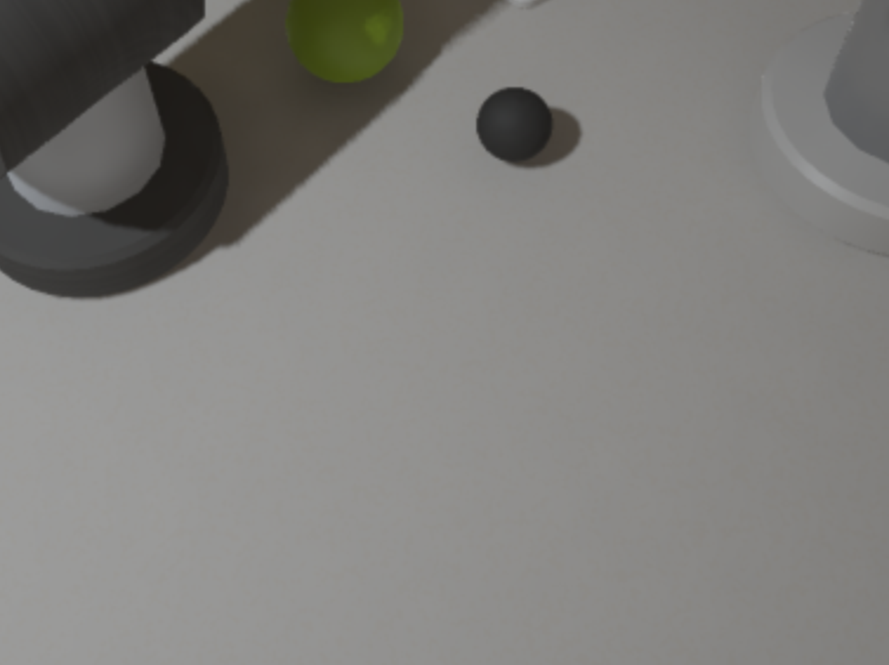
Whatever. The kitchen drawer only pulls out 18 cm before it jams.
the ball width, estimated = 3.8 cm
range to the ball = 57.5 cm
